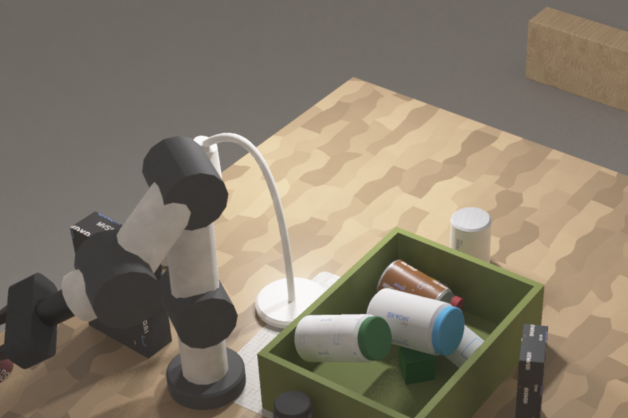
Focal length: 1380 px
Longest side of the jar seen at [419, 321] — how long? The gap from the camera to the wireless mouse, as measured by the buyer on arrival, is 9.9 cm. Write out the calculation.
Distance from the camera ≈ 223.4 cm
Endpoints: (367, 310), (463, 334)
Size in pixels = √((463 − 367)² + (334 − 310)²) = 99 px
Real size = distance from the camera × size in pixels / focal length = 223.4 × 99 / 1380 = 16.0 cm
